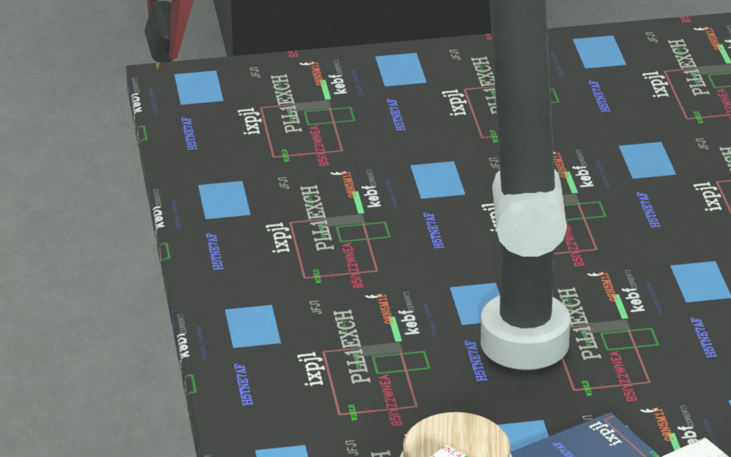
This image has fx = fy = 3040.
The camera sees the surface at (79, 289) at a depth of 4.25 metres.
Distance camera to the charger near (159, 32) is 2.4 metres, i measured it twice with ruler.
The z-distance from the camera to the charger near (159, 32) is 2.4 metres.
